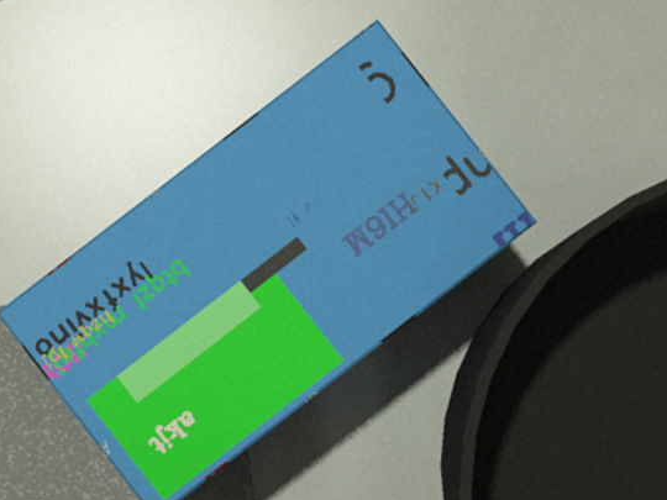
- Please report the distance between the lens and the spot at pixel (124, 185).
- In camera coordinates, the spot at pixel (124, 185) has a depth of 51.5 cm.
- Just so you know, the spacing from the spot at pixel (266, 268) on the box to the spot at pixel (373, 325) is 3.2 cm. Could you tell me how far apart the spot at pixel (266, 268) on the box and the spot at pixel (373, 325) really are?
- The vector from the spot at pixel (266, 268) on the box to the spot at pixel (373, 325) has a length of 3.2 cm.
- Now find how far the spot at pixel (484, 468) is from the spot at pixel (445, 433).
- Measured point to point, the spot at pixel (445, 433) and the spot at pixel (484, 468) are 1.9 cm apart.
